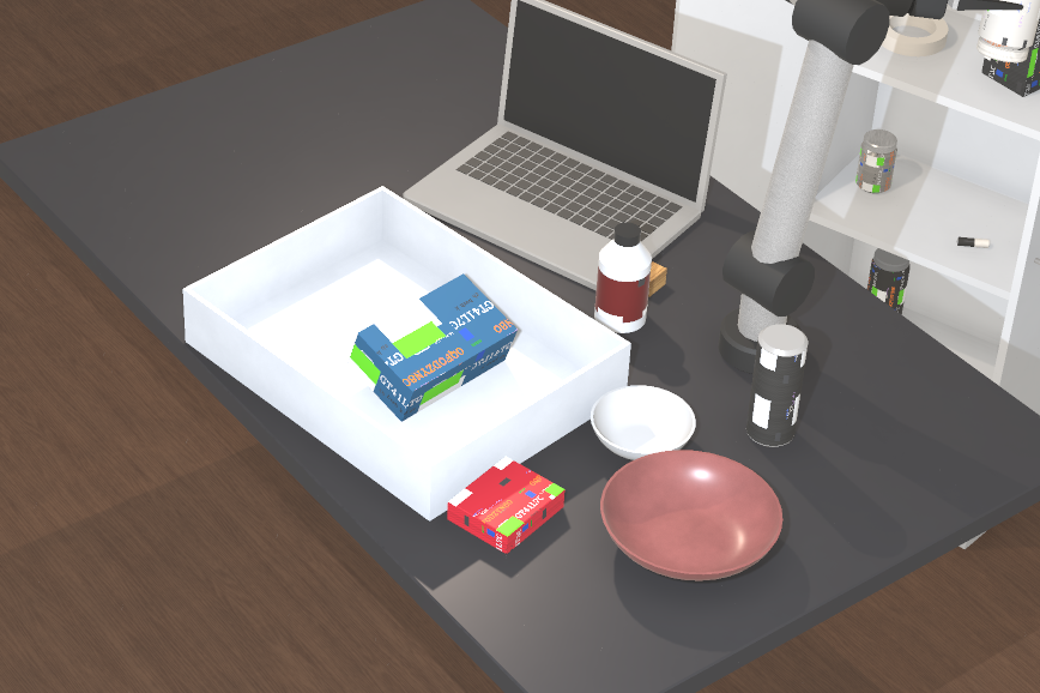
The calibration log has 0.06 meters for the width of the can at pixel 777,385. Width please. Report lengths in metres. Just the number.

0.06

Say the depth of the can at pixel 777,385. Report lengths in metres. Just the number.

2.99

